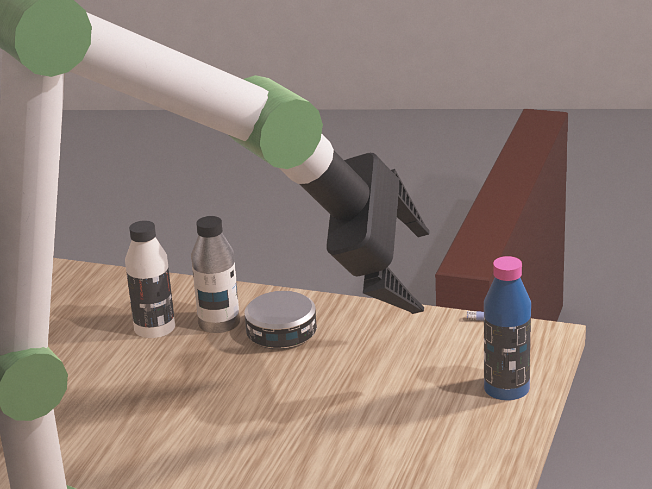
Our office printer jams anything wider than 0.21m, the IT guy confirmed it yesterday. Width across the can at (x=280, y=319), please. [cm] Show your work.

Depth: about 177.6 cm
Opposite edges: (245, 322), (315, 317)
Size in pixels = sqrt((315 - 245)^2 + (322 - 317)^2) = 70 px
Focal length: about 1500 px
Physical size = depth * size in pixels / focal length = 177.6 * 70 / 1500 = 8.3 cm
